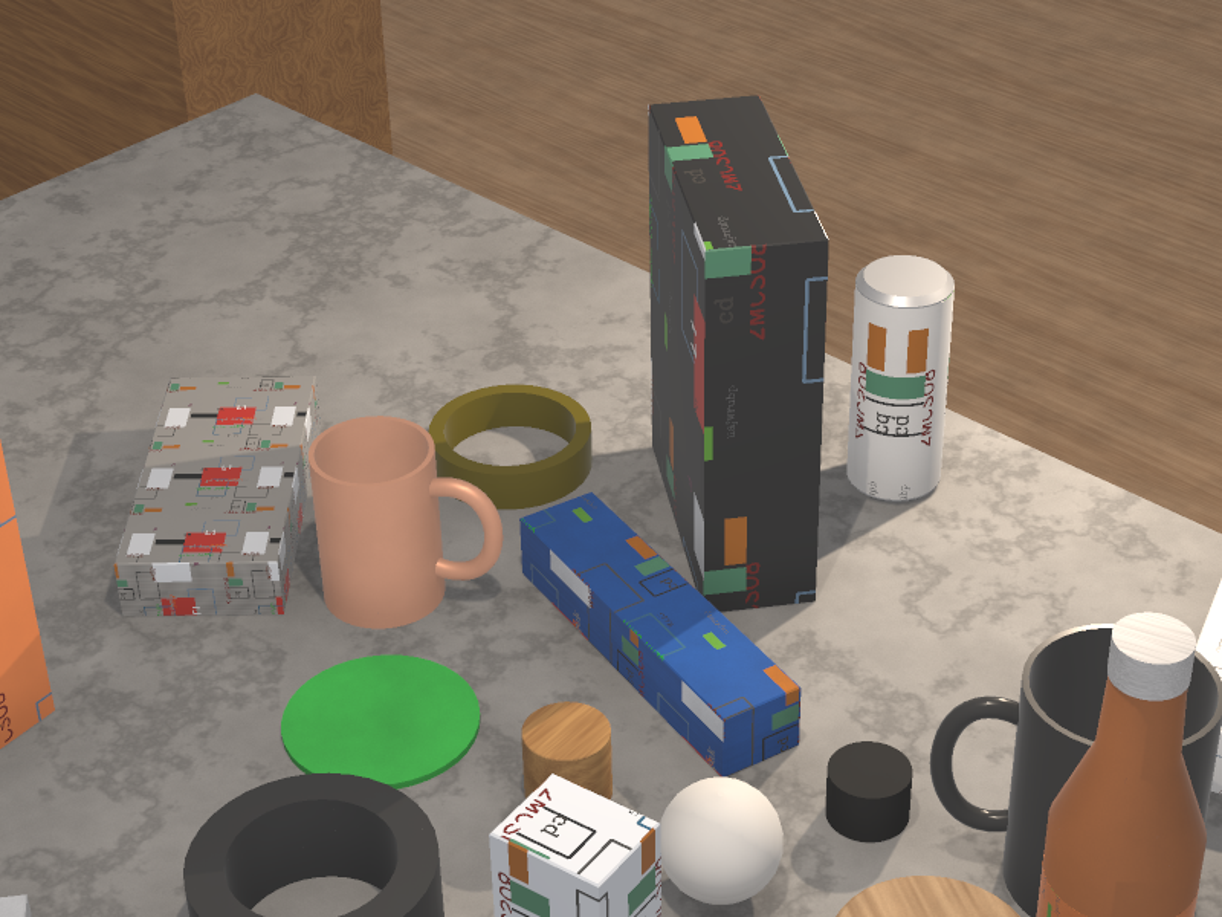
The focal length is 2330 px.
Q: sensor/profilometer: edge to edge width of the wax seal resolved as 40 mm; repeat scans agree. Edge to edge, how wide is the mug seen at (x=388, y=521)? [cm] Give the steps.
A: Depth ≈ 120.4 cm
Endpoints: (316, 529), (495, 509)
Size in the image = √((495 − 316)² + (529 − 509)²) = 180 px
Real size = depth × size in the image ÷ focal length = 120.4 × 180 ÷ 2330 = 9.3 cm
